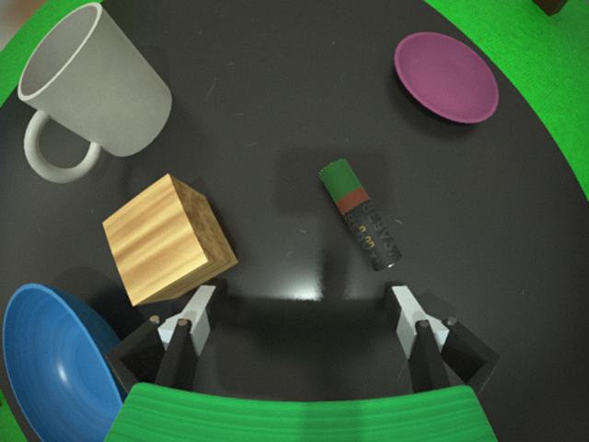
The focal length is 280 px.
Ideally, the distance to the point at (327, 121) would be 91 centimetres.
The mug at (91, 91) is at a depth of 11.5 centimetres.
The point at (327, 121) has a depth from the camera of 17.6 centimetres.
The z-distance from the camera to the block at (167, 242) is 12.1 centimetres.
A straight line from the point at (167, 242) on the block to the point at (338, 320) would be 10.5 centimetres long.
